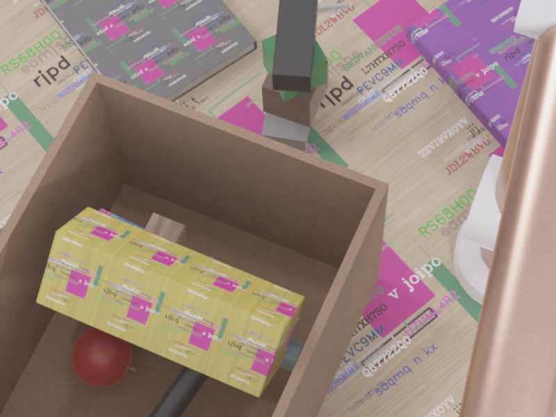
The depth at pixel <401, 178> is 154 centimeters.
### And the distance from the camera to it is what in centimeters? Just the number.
154

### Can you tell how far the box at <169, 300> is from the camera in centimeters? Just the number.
122

